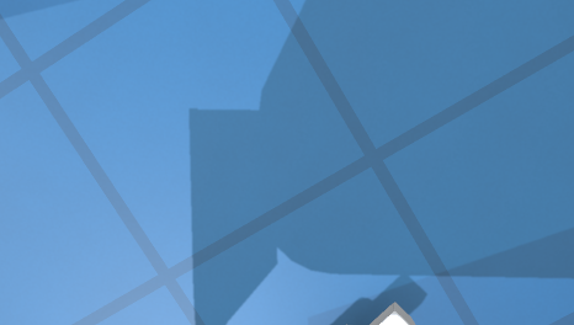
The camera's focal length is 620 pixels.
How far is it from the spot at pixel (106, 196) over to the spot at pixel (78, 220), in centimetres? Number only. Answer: 1
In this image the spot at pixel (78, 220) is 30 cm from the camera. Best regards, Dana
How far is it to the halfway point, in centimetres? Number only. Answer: 15
